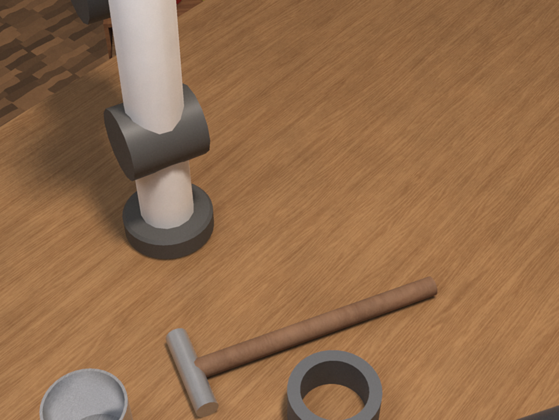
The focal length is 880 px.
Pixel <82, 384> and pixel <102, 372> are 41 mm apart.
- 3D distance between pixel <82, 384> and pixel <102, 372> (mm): 41
